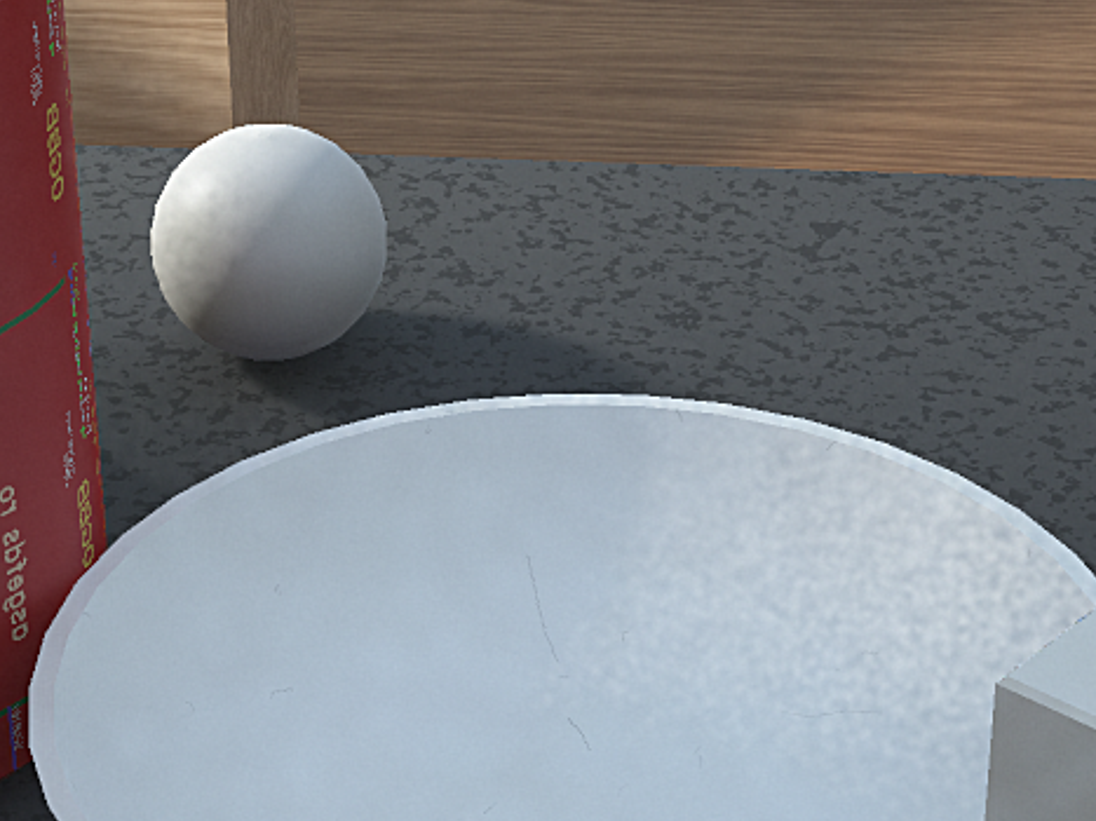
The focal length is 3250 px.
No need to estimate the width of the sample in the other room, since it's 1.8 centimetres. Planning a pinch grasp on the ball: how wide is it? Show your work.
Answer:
Distance from the camera ~ 50.9 cm
Edges: (185, 158), (351, 324)
Size in the image = sqrt((351 - 185)**2 + (324 - 158)**2) = 235 px
Actual size = distance from the camera * size in the image / focal length = 50.9 * 235 / 3250 = 3.7 cm
